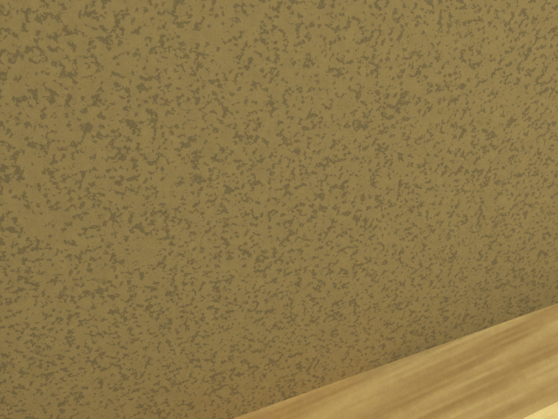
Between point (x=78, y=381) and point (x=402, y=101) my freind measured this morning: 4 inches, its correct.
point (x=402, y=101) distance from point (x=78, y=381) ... 4 inches
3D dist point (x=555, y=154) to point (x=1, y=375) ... 6 inches
